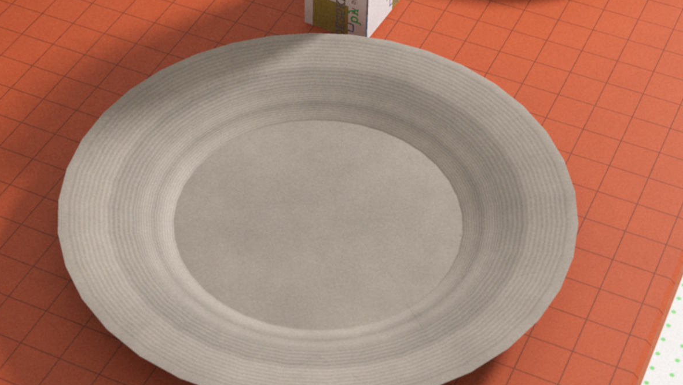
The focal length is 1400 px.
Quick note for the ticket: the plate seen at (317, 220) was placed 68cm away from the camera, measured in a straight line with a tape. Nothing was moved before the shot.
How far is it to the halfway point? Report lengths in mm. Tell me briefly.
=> That comes to 340 mm.
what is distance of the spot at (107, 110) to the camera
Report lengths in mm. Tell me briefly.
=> 711 mm from the camera.
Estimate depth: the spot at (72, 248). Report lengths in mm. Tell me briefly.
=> The camera is 644 mm from the spot at (72, 248).
